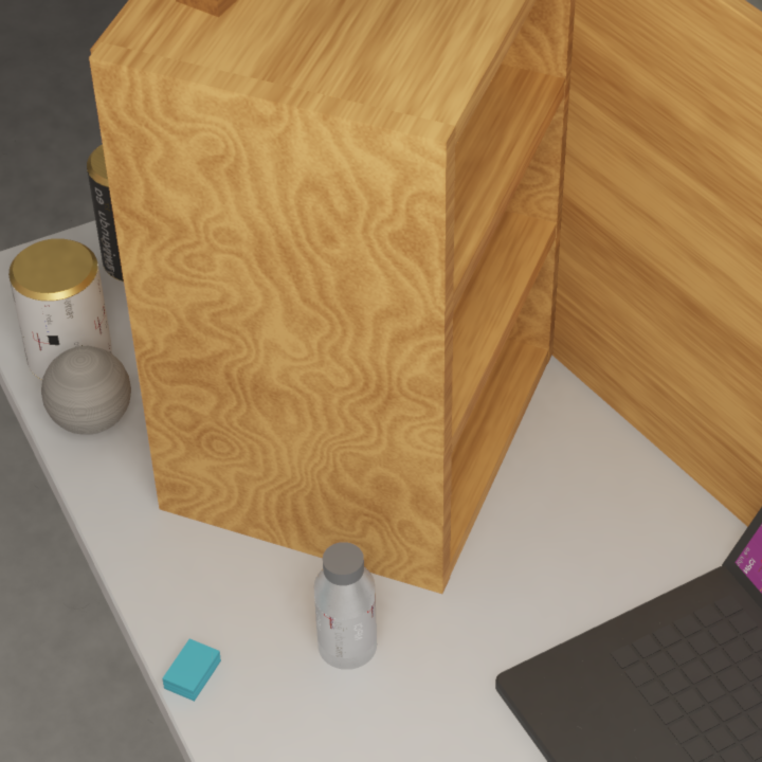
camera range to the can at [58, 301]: 1.65 m
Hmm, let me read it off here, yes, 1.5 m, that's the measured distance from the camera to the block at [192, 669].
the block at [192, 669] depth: 1.5 m
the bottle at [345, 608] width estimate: 0.04 m
